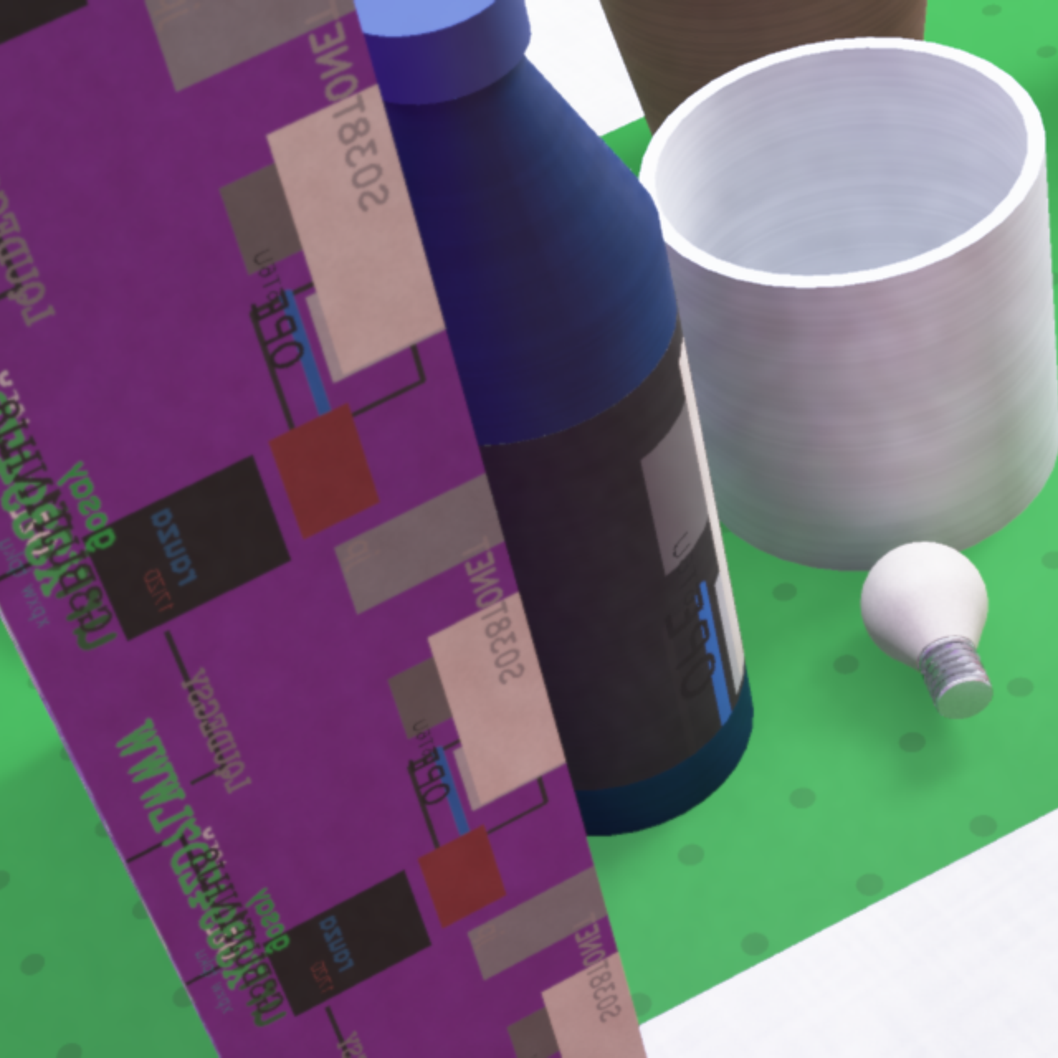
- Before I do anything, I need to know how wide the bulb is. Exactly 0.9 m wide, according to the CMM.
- About 0.9 inches, going by the photo. Is 0.9 m a typo?
